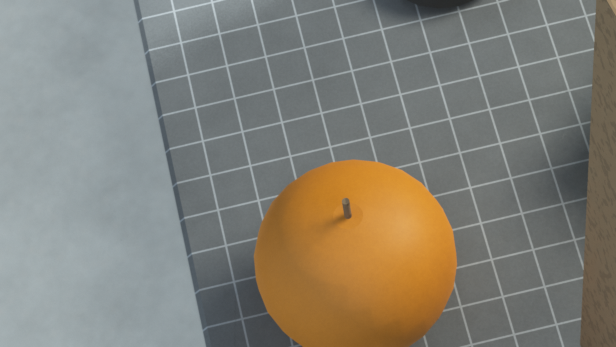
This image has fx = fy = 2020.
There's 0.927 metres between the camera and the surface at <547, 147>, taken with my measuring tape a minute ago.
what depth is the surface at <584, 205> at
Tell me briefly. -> The camera is 0.91 metres from the surface at <584, 205>.
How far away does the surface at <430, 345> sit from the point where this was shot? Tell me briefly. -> The camera is 0.883 metres from the surface at <430, 345>.
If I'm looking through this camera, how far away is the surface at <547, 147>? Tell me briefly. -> I'll go with the given 0.927 metres.
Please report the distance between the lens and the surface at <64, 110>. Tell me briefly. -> 2.073 metres from the camera.
